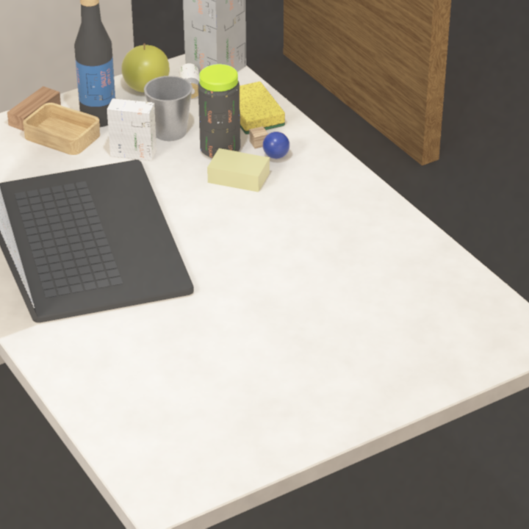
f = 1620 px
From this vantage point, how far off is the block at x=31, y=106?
Approx. 264 cm
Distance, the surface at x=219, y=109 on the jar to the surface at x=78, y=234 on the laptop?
Approx. 30 cm
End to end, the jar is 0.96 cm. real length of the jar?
0.96 cm can't be right. It looks like about 13 cm.
